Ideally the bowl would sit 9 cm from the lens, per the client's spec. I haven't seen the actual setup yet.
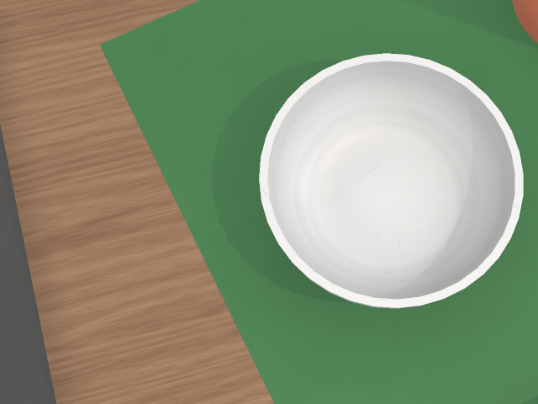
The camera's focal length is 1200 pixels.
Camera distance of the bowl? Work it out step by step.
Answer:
True size ≈ 9.4 cm
Endpoints: (276, 237), (506, 122)
Size in the image = √((506 - 276)² + (237 - 122)²) = 257 px
Depth = focal length · true size / size in the image = 1200 · 9.4 / 257 = 43.9 cm
